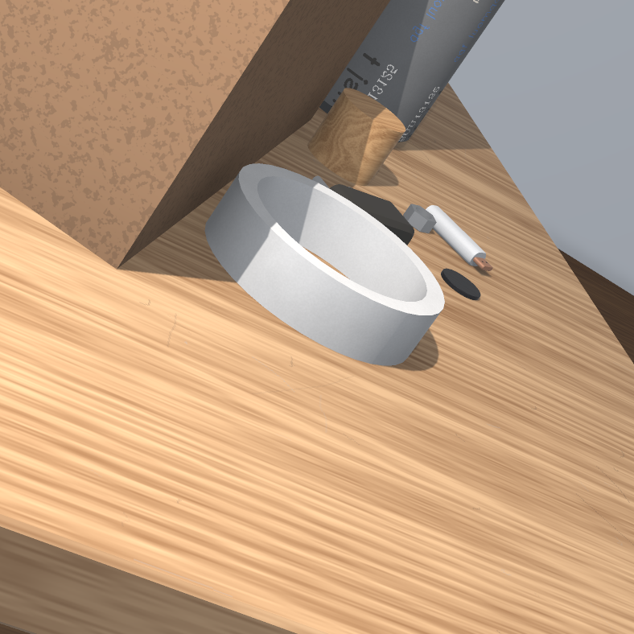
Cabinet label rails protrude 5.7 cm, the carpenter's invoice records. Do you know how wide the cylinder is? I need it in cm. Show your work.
Distance ≈ 81.6 cm
Opposite edges: (325, 116), (386, 157)
Apparent size = √((386 − 325)² + (157 − 116)²) = 73 px
Focal length ≈ 1770 px
True size = distance × apparent size ÷ focal length = 81.6 × 73 ÷ 1770 = 3.4 cm
